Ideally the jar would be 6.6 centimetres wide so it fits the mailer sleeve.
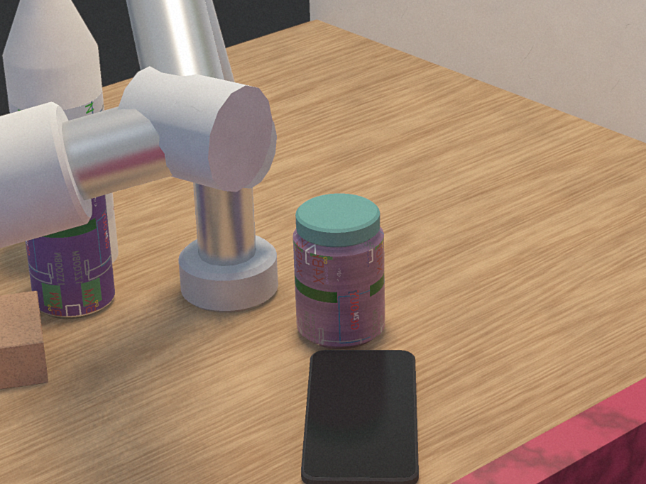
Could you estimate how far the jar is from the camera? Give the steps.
Real size ~ 6.6 cm
Opposite edges: (295, 272), (384, 270)
Apparent size = sqrt((384 - 295)**2 + (272 - 270)**2) = 89 px
Focal length ~ 1560 px
Depth = focal length * real size / apparent size = 1560 * 6.6 / 89 = 115.7 cm
